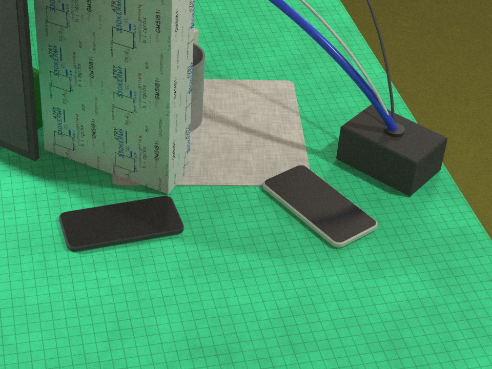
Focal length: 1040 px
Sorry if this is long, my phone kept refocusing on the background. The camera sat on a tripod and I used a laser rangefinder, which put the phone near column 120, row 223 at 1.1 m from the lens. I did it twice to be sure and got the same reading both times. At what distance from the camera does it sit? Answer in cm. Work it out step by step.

Distance ≈ 110.0 cm (from the question)
Answer: 110.0 cm
